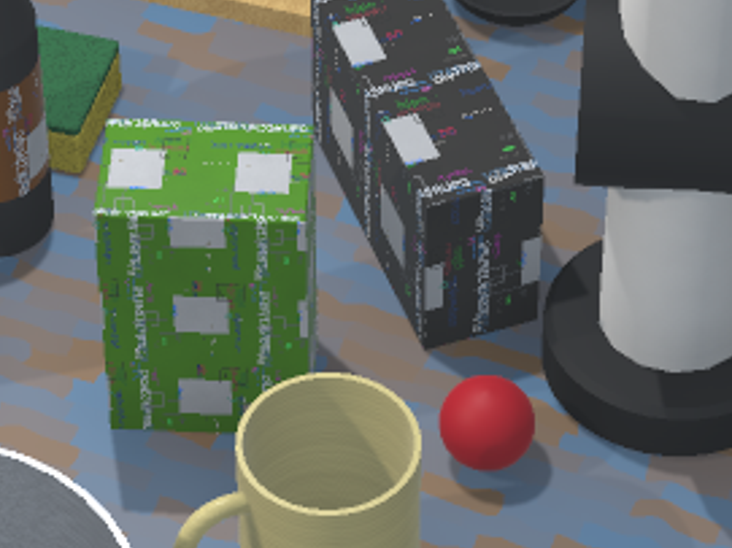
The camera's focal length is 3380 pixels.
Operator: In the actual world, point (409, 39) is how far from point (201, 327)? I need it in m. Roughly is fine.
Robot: 0.2m.
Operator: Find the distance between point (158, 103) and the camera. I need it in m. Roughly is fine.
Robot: 1.8m.
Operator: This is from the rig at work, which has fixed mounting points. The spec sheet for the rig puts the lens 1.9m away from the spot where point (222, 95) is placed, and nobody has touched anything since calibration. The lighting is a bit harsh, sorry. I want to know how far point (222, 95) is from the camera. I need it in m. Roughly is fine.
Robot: 1.9m.
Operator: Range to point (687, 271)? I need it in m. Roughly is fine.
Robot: 1.7m.
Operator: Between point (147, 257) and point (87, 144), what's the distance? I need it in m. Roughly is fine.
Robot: 0.2m.
